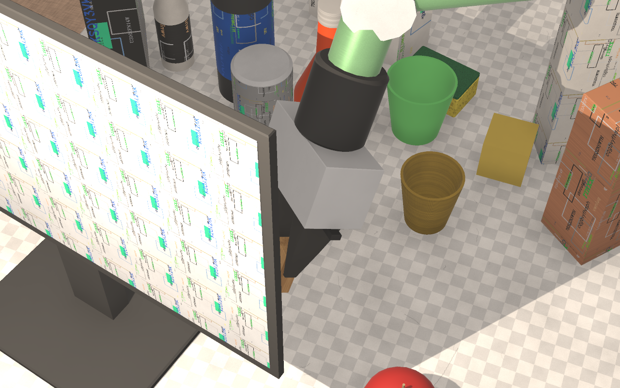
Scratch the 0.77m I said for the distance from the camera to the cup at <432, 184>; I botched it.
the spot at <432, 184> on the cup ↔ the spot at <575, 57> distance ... 0.21m
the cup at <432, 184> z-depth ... 1.05m
